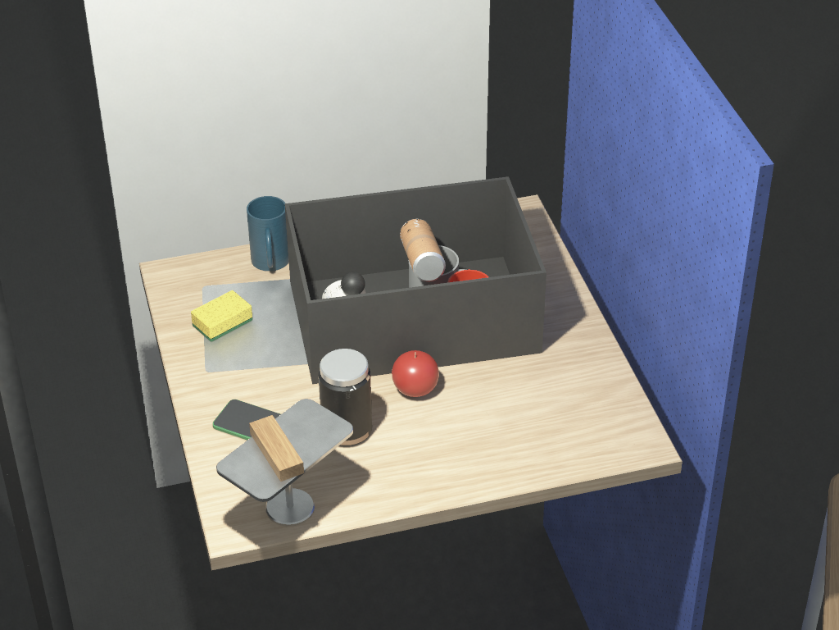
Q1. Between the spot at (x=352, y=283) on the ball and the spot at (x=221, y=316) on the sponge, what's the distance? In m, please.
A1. 0.23 m.

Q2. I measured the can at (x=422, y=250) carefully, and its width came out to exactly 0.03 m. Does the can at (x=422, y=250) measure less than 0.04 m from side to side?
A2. Yes.

